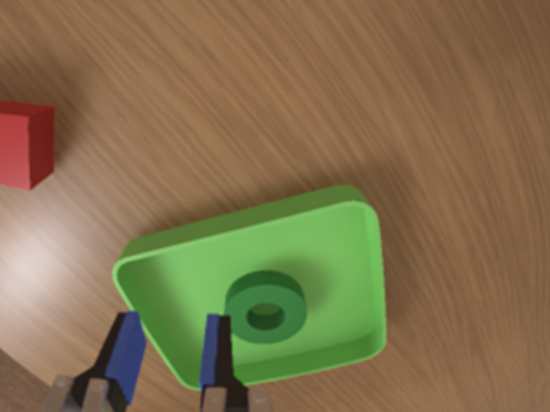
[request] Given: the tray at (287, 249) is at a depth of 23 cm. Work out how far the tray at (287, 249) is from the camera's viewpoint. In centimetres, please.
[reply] 23 cm
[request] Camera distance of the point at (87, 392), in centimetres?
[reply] 8.1 cm
